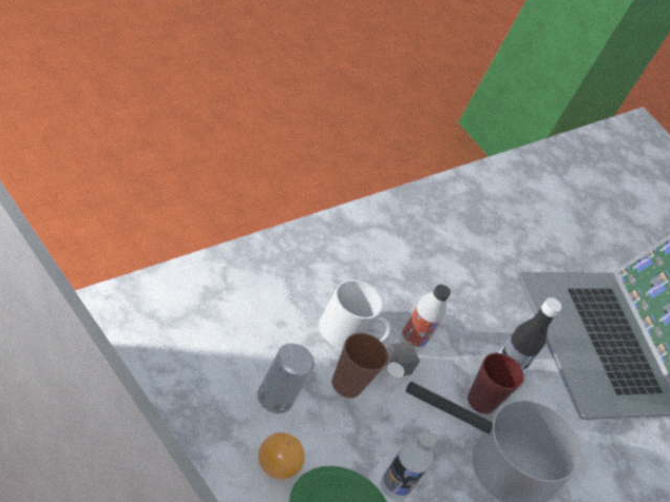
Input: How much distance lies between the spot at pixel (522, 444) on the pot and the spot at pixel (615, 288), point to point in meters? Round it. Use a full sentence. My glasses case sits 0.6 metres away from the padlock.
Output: In the real scene, the spot at pixel (522, 444) on the pot and the spot at pixel (615, 288) are separated by 0.5 metres, point to point.
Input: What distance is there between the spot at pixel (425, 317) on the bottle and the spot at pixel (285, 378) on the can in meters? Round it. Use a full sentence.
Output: The 3D distance between the spot at pixel (425, 317) on the bottle and the spot at pixel (285, 378) on the can comes to 0.3 metres.
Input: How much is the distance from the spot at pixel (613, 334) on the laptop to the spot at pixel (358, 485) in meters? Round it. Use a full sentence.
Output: The segment joining the spot at pixel (613, 334) on the laptop and the spot at pixel (358, 485) has a length of 0.7 metres.
